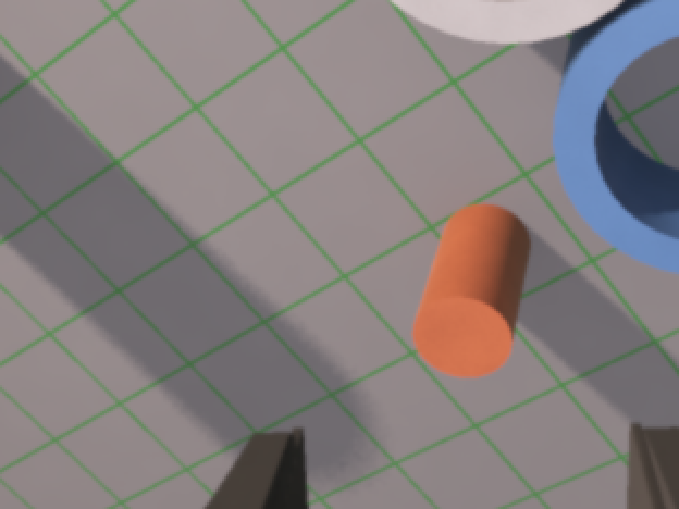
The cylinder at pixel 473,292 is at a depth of 0.392 m.
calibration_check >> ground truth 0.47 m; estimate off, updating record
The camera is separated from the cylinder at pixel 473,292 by 0.47 m.
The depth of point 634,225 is 0.448 m.
